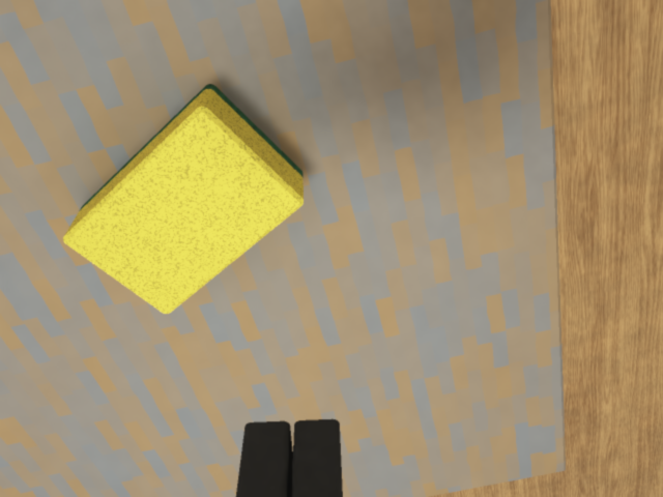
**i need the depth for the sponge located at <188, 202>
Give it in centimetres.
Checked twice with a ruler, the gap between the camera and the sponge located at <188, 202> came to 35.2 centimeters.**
35.2 centimeters

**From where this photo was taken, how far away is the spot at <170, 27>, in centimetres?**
33.7 centimeters

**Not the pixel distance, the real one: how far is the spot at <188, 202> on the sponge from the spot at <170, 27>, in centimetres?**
9.9 centimeters

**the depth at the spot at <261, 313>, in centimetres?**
45.4 centimeters

